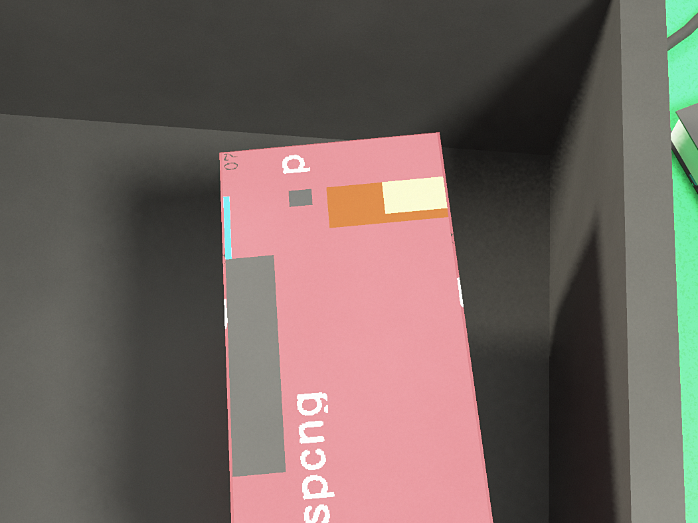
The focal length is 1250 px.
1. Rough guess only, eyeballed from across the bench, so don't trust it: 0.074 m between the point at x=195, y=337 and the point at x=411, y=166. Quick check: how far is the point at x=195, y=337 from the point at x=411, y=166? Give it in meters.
Approximately 0.132 m
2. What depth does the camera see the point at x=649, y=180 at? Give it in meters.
Approximately 0.354 m
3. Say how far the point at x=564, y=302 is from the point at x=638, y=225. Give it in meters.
Approximately 0.089 m
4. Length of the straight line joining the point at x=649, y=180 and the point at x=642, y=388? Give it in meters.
Approximately 0.062 m
